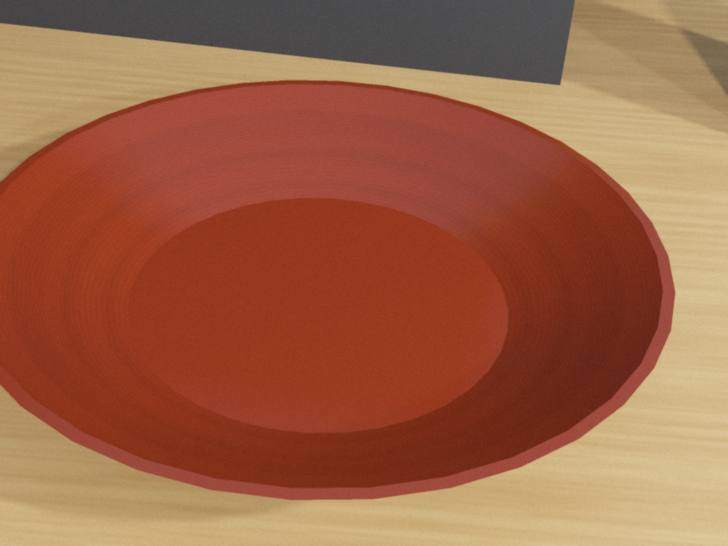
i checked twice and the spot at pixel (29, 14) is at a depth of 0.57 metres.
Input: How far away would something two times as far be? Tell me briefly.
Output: That comes to 1.14 metres.
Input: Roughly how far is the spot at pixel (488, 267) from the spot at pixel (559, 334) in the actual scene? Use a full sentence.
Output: Measured in 3D, the distance from the spot at pixel (488, 267) to the spot at pixel (559, 334) is 0.052 metres.
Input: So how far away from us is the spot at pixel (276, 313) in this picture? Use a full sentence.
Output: The distance between the lens and the spot at pixel (276, 313) is 0.379 metres.
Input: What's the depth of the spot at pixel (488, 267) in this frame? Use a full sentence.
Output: The spot at pixel (488, 267) has a depth from the camera of 0.407 metres.
